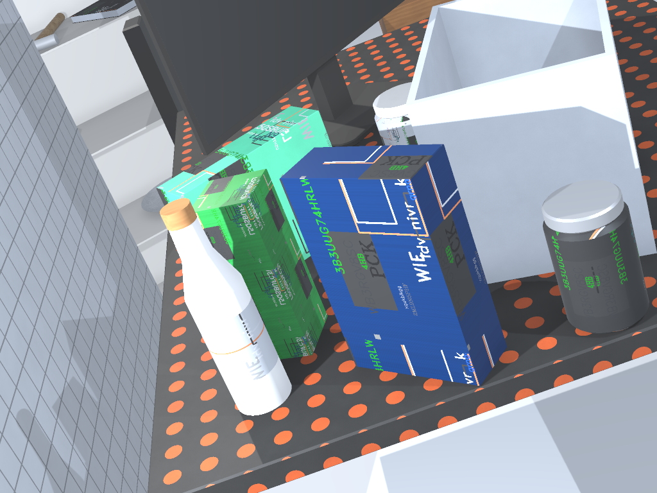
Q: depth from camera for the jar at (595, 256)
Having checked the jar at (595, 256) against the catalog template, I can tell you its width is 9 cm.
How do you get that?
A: True size ~ 9.0 cm (from the question)
Edges: (554, 267), (637, 246)
Apparent size = sqrt((637 - 554)**2 + (267 - 246)**2) = 86 px
Focal length ~ 960 px
Distance = focal length * true size / apparent size = 960 * 9.0 / 86 = 100.5 cm
